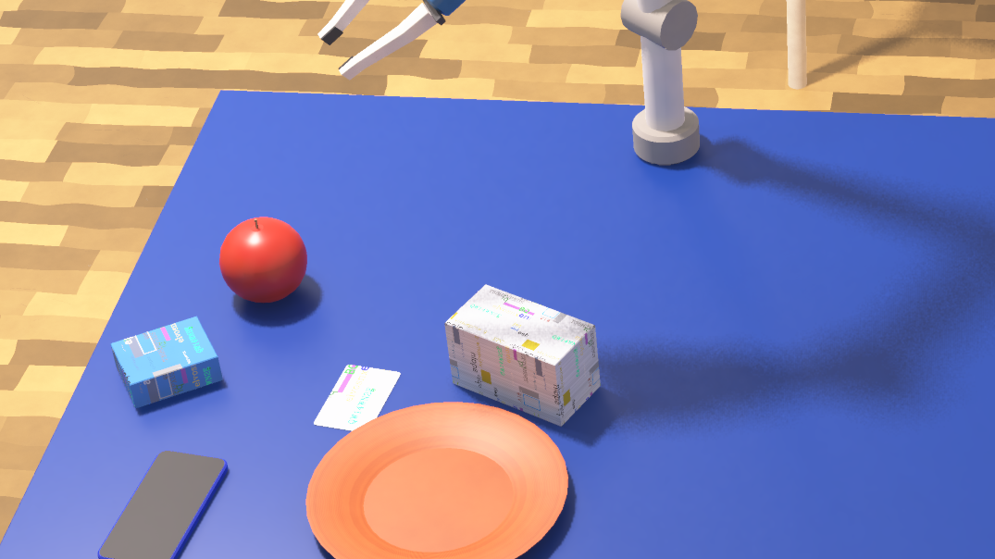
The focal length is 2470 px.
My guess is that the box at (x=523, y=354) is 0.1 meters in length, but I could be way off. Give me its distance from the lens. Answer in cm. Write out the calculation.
Actual size ≈ 15.1 cm
Opposite edges: (445, 323), (600, 384)
Apparent size = √((600 − 445)² + (384 − 323)²) = 167 px
Depth = focal length × actual size / apparent size = 2470 × 15.1 / 167 = 223.3 cm
